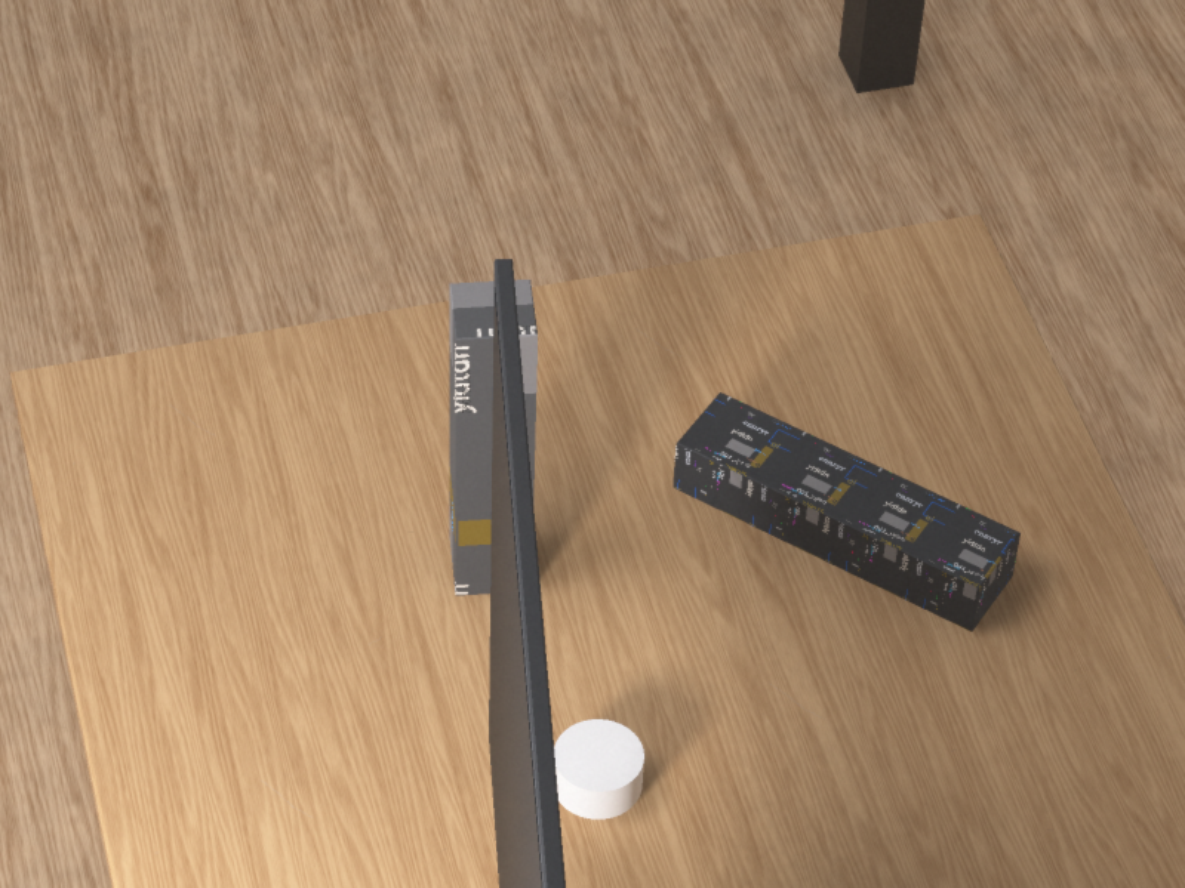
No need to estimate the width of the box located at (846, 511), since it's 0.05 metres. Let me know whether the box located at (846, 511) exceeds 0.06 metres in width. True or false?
False

